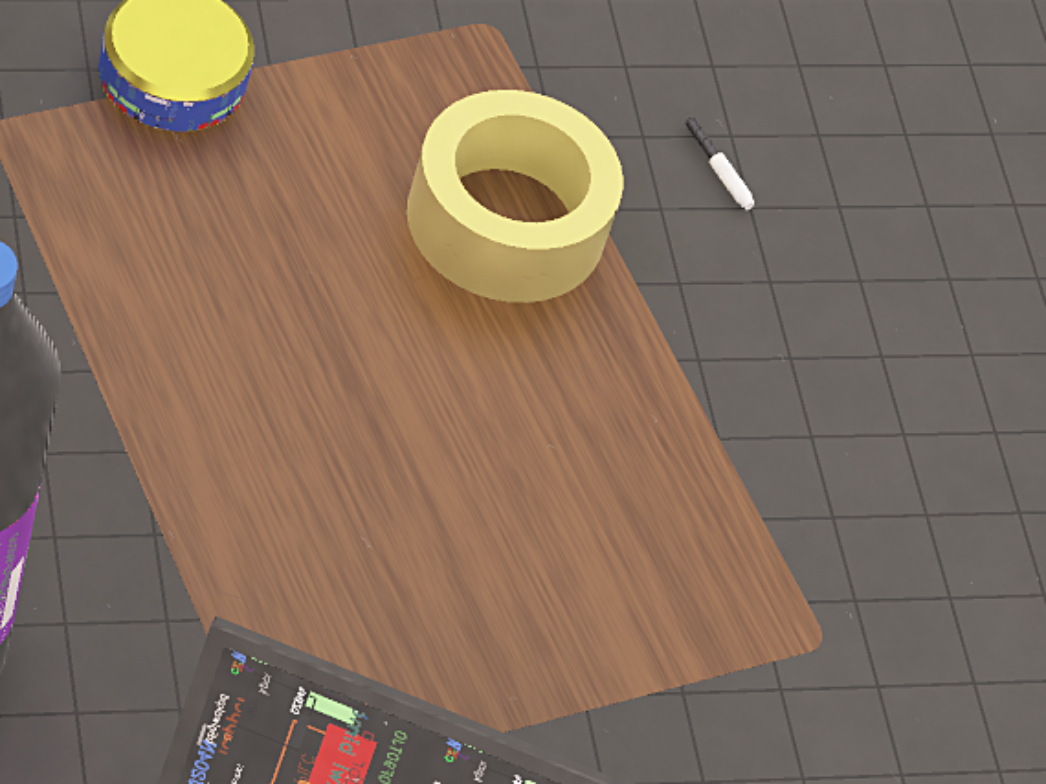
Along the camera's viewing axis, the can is 2.34m out.
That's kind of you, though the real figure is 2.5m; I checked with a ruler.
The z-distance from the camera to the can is 2.5m.
